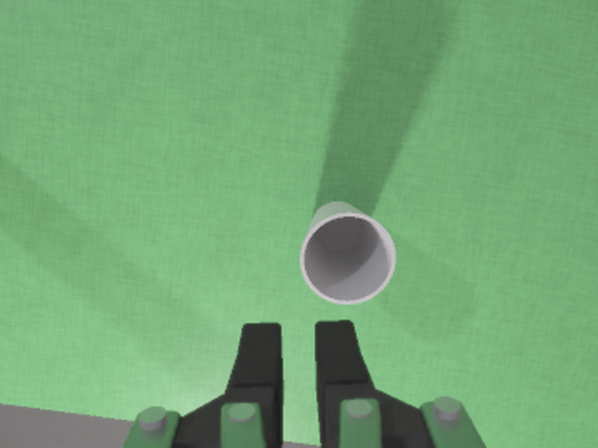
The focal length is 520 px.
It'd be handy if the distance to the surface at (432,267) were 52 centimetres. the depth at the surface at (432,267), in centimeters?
51.6

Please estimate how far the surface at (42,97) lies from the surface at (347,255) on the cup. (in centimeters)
31.5

